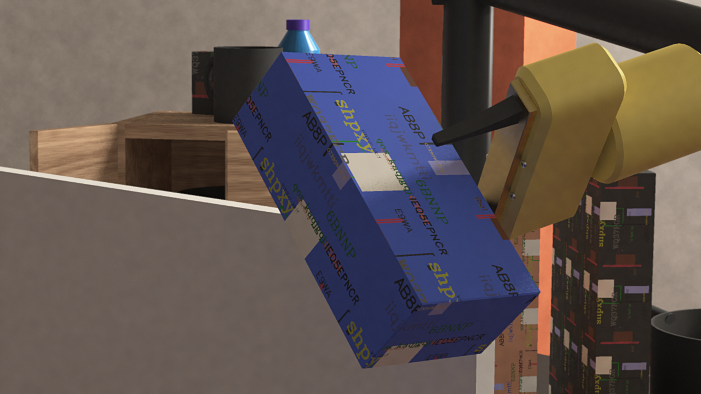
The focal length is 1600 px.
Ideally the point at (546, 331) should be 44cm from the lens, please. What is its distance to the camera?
Somewhere near 307cm.
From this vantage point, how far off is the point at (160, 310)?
Its depth is about 136.3cm.
